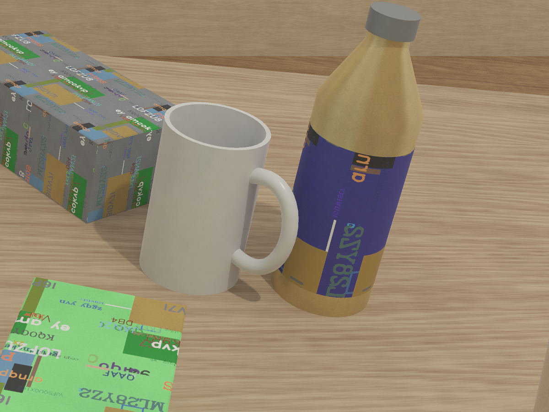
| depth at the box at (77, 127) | 68.1 cm |
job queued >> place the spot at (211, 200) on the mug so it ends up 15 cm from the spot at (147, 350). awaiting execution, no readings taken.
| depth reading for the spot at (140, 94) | 75 cm |
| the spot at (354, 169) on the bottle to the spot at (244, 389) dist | 14.2 cm |
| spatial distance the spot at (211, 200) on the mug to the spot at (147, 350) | 16.2 cm |
